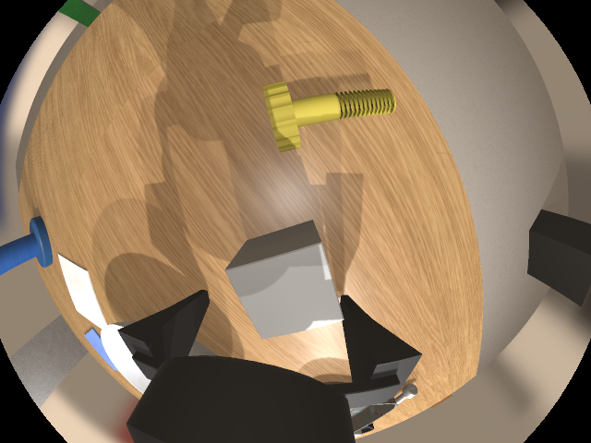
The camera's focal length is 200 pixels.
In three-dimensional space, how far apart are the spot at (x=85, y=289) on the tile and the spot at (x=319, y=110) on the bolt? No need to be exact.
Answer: roughly 34 cm
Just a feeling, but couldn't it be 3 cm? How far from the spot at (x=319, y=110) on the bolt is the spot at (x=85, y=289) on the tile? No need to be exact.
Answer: The distance is about 34 cm.
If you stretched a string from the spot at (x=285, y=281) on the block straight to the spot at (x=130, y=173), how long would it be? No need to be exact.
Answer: That's roughly 15 cm.
